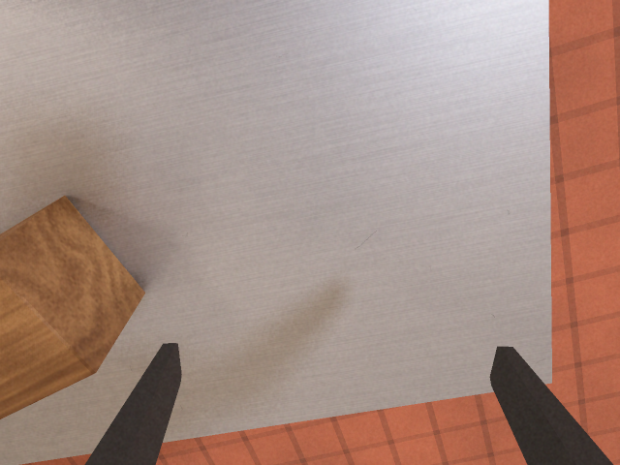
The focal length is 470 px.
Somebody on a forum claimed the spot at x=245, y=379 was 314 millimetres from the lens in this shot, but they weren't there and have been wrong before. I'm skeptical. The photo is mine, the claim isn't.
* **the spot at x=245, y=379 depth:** 239 millimetres.
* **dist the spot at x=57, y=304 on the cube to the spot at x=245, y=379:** 104 millimetres.
